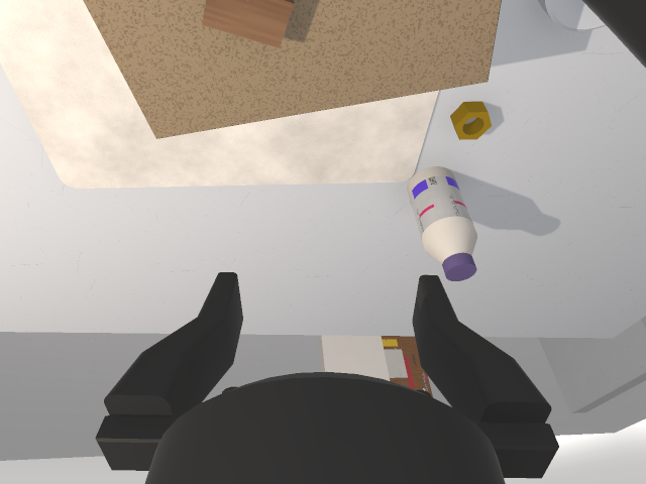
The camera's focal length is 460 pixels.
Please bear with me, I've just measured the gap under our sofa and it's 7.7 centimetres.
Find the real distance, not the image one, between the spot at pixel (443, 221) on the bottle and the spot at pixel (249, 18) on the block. roughly 28.1 centimetres
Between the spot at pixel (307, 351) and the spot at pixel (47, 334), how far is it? roughly 139.5 centimetres
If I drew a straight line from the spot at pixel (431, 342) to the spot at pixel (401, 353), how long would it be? roughly 237.1 centimetres
